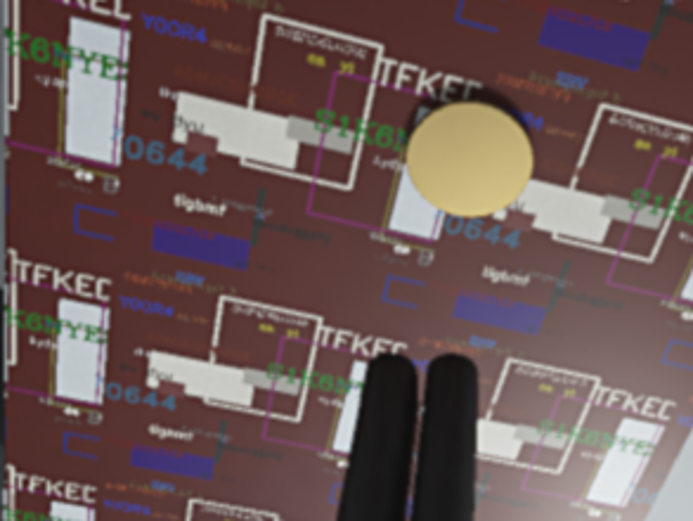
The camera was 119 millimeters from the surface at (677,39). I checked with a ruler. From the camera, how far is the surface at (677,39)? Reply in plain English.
The depth is 119 millimeters.

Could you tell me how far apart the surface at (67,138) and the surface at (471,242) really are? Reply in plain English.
It comes to 56 millimeters.

